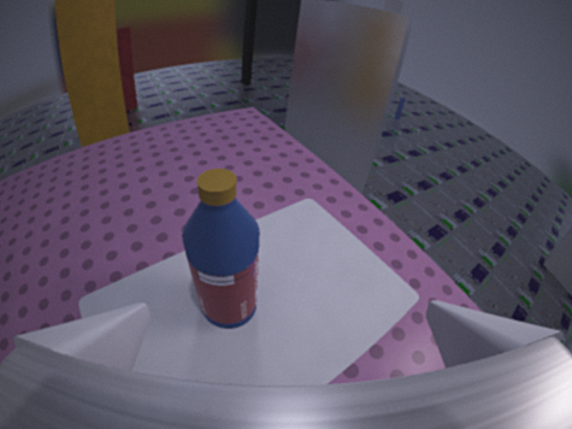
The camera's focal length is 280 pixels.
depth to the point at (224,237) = 0.211 metres.
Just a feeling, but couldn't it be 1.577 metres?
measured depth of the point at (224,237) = 0.211 metres.
